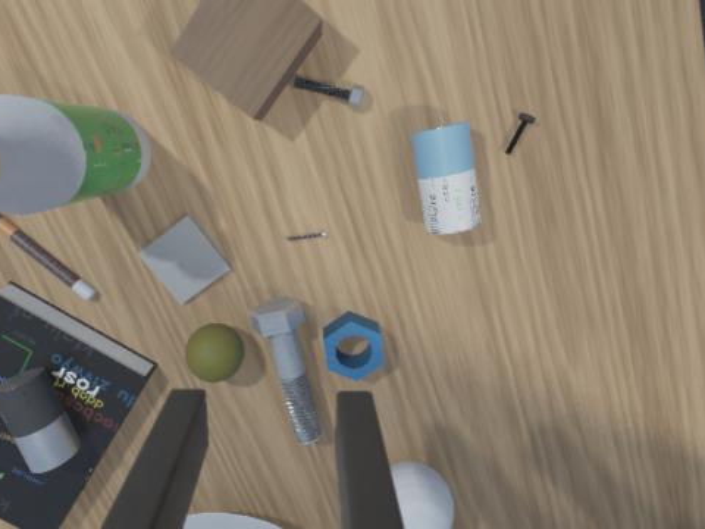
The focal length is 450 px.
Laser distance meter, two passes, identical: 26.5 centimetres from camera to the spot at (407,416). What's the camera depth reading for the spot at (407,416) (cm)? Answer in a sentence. The range from the camera to the spot at (407,416) is 26.5 cm.
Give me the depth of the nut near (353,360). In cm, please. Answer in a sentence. The camera sees the nut near (353,360) at a depth of 24.6 cm.
